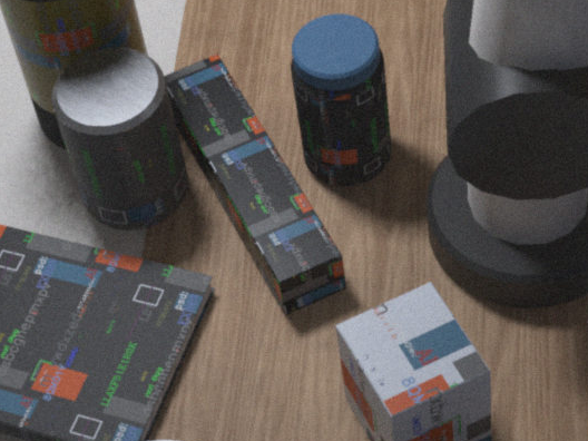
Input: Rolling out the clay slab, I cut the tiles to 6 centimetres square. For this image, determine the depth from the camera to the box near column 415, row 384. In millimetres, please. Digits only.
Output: 960
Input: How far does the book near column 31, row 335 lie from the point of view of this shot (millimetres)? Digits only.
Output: 1093
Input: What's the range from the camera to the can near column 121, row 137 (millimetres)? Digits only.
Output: 1072
